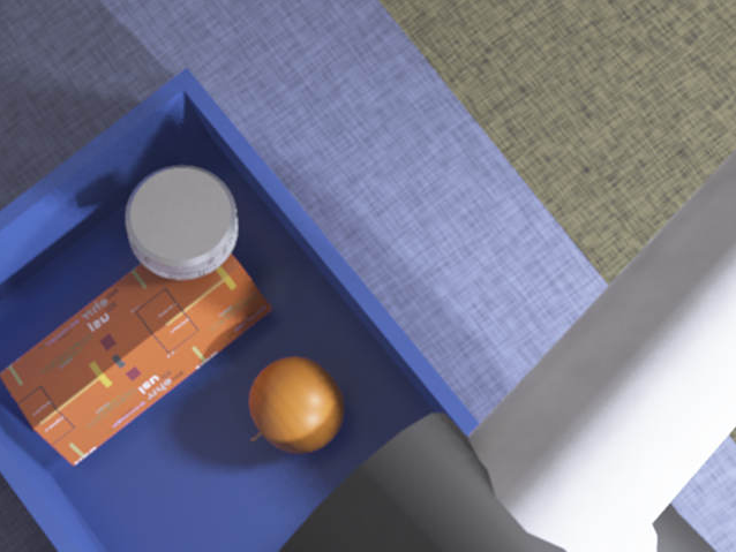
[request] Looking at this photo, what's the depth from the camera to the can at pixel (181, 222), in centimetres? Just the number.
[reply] 138.6
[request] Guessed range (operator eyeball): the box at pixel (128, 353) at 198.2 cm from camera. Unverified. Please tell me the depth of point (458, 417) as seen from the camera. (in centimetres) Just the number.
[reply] 132.9
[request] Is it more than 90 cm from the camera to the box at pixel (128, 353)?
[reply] yep
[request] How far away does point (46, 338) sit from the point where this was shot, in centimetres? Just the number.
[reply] 143.2
